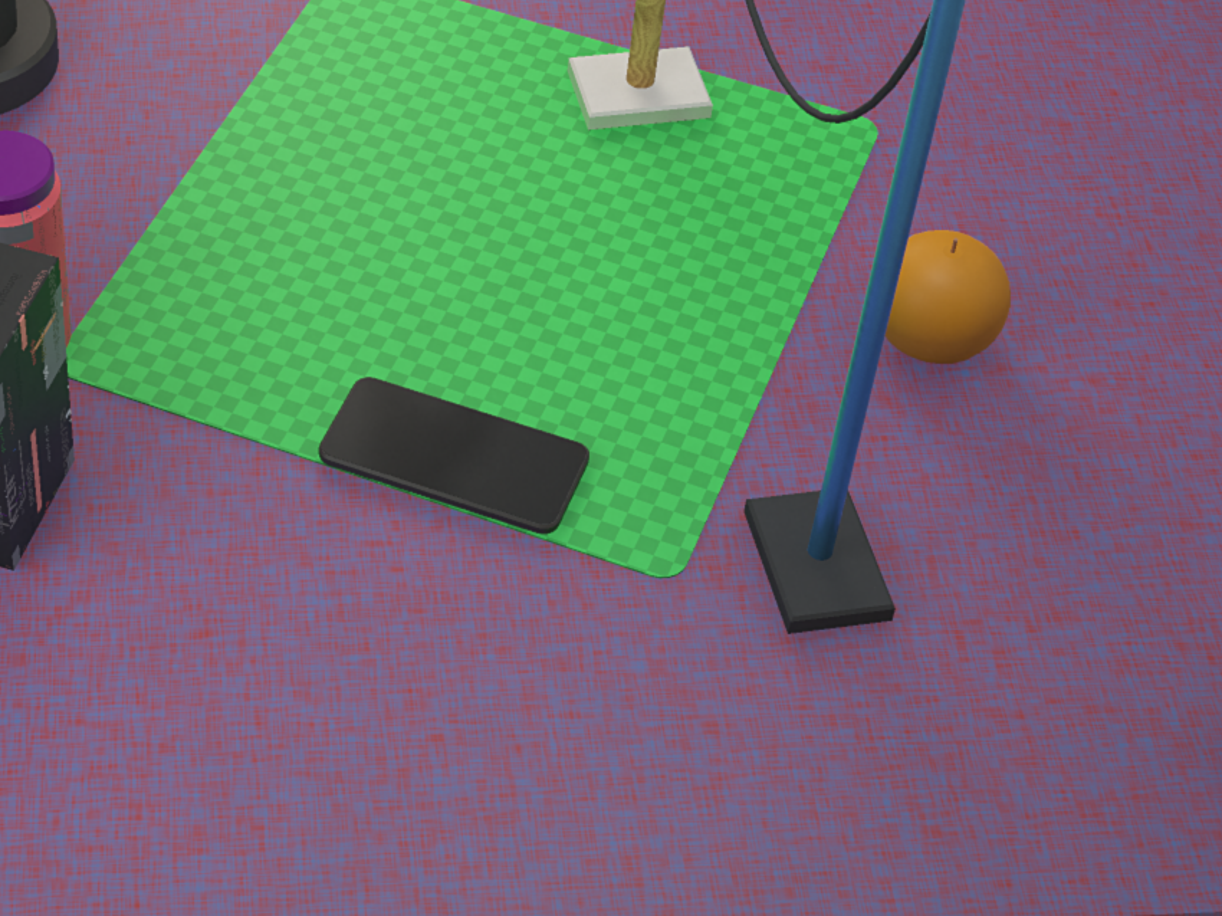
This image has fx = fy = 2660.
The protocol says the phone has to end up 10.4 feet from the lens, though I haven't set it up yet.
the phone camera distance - 5.2 feet
